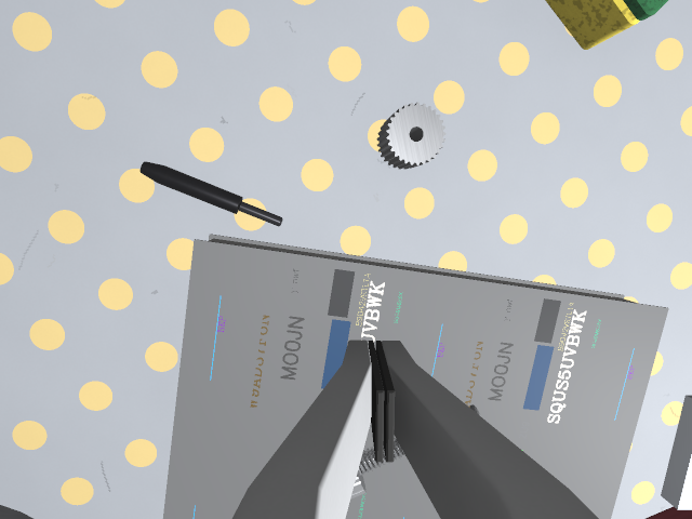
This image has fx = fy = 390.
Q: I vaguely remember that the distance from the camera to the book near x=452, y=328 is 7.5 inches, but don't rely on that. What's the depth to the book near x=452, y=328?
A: 6 inches
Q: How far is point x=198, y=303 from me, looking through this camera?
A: 5.5 inches
